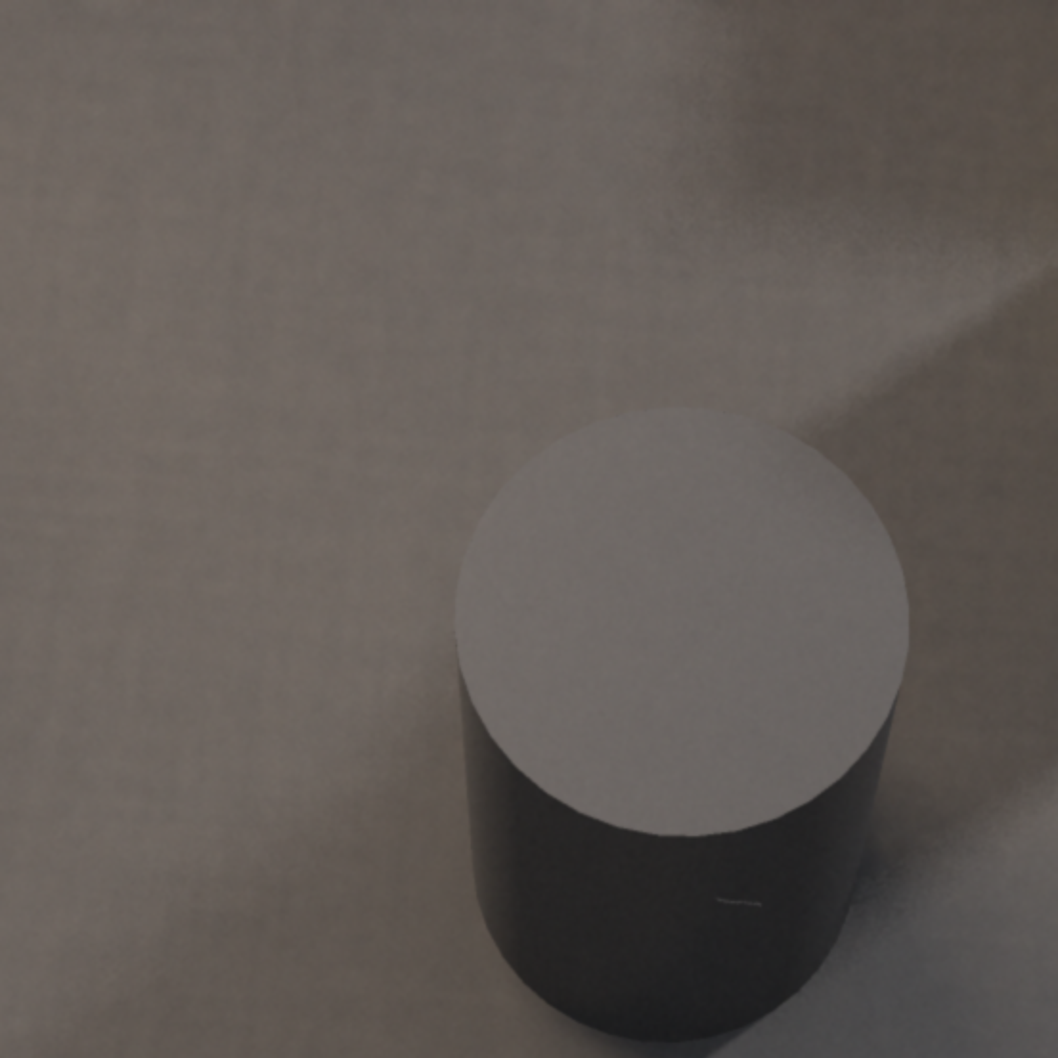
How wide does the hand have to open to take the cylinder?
0.036 meters, roughly.
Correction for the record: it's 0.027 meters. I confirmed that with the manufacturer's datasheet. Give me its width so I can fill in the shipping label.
0.027 meters
